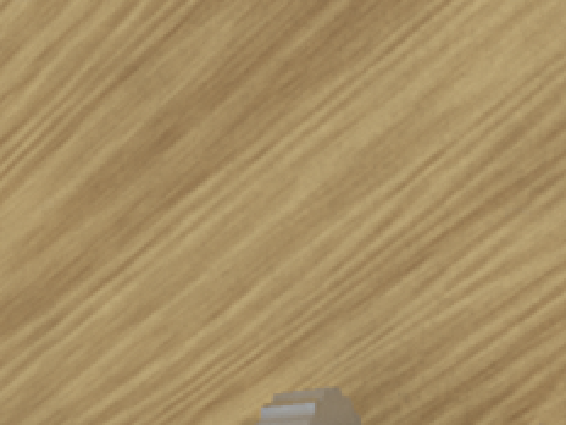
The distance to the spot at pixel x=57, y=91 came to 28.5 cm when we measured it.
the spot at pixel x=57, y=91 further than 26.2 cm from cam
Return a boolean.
true
